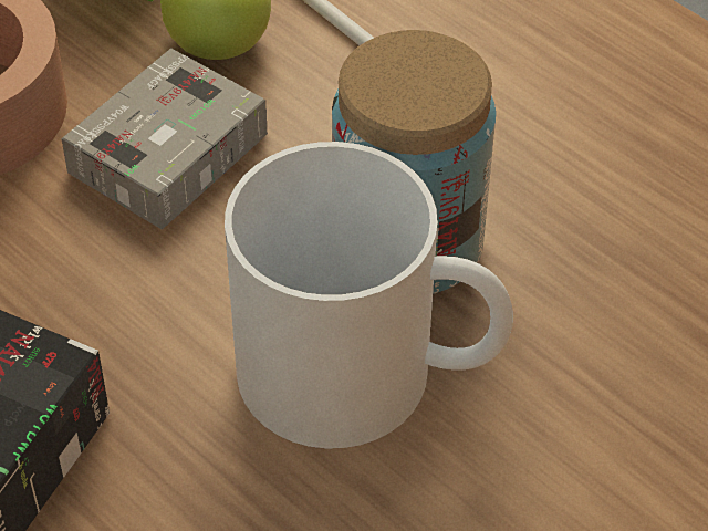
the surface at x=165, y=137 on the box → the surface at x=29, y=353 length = 0.162 m
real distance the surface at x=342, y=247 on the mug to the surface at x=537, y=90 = 0.185 m
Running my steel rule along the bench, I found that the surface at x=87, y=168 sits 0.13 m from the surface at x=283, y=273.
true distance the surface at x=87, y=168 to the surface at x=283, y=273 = 0.13 m
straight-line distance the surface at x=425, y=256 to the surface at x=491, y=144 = 0.095 m
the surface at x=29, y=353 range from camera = 0.741 m
